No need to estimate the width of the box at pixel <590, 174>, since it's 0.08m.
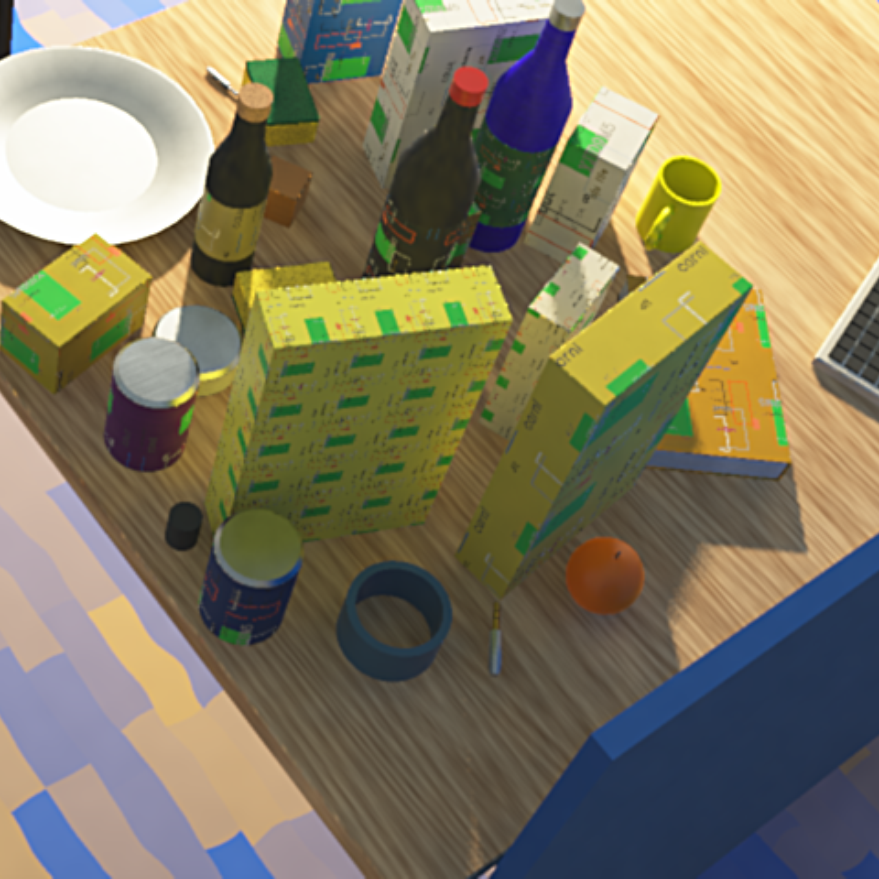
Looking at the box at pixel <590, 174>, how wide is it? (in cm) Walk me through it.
True span = 8.0 cm, as given
So the width is 8.0 cm.
